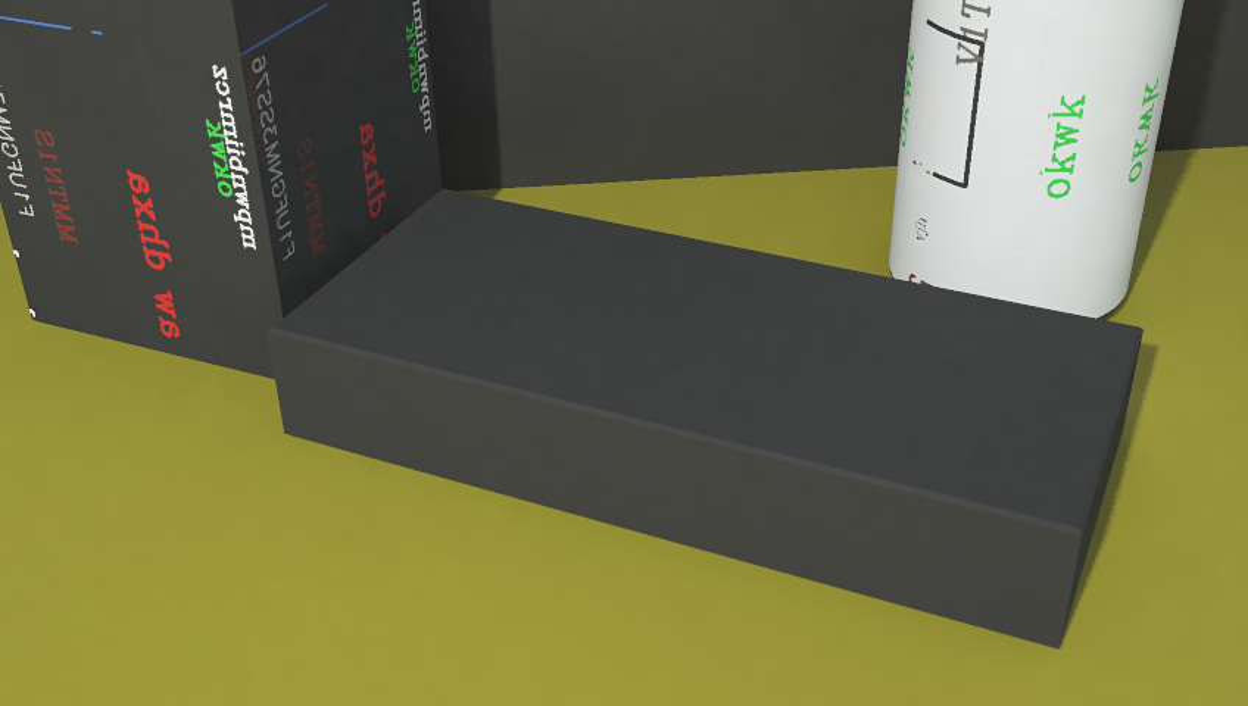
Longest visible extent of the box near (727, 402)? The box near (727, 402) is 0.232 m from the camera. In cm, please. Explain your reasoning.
Depth: about 23.2 cm (from the question)
Edges: (336, 275), (1104, 489)
Size in the image = sqrt((1104 - 336)^2 + (489 - 275)^2) = 797 px
Focal length: about 1480 px
Real size = depth * size in the image / focal length = 23.2 * 797 / 1480 = 12.5 cm
